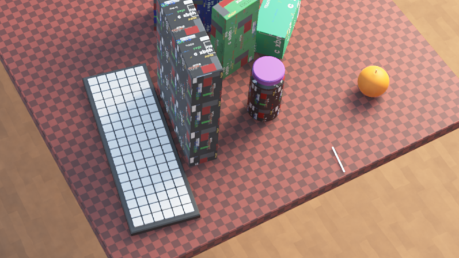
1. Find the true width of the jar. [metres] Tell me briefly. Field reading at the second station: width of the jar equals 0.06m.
The jar has a width of 0.06m.
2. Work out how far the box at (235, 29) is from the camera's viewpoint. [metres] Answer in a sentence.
The z-distance from the camera to the box at (235, 29) is 1.88m.
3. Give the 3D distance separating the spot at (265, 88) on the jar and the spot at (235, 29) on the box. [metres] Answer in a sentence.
A string stretched from the spot at (265, 88) on the jar to the spot at (235, 29) on the box would measure 0.13m.
